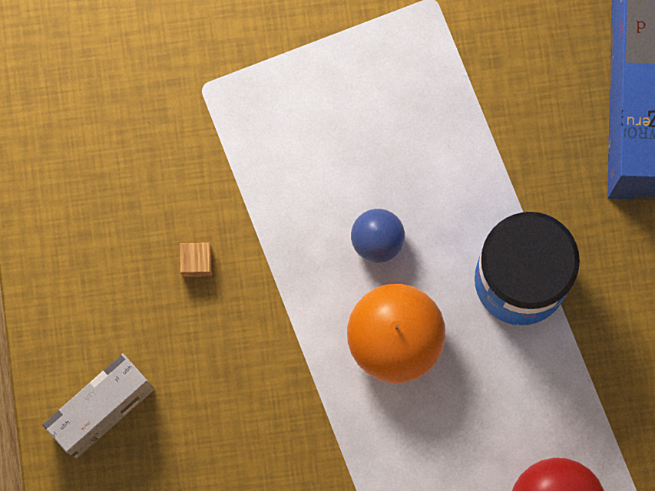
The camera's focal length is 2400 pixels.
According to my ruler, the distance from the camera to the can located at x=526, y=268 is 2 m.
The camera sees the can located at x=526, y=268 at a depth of 2 m.
